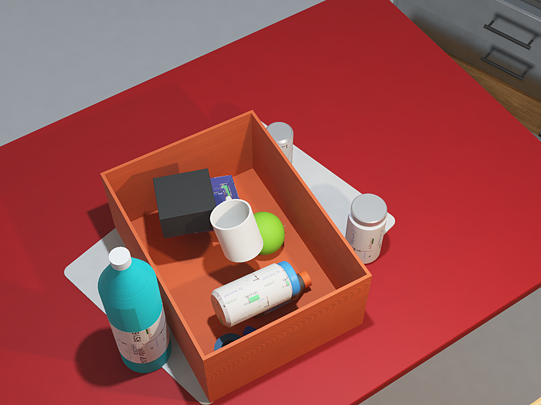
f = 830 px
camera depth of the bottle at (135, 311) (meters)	1.23
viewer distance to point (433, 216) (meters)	1.59
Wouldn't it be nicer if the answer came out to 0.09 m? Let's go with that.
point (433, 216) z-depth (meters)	1.59
